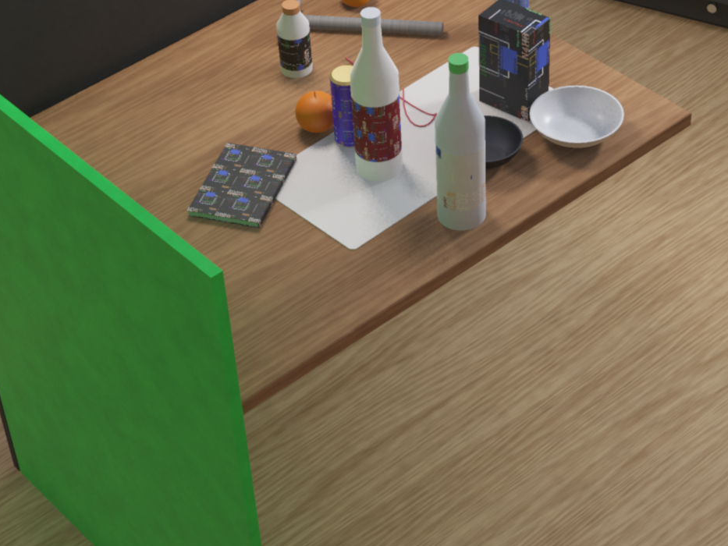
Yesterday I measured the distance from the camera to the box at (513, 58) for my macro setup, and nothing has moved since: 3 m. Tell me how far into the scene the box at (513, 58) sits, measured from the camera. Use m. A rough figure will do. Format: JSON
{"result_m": 3}
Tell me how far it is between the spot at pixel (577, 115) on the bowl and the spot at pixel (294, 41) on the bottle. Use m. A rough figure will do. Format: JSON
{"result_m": 0.5}
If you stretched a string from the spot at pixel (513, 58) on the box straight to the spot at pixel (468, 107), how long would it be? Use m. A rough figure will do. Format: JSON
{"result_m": 0.3}
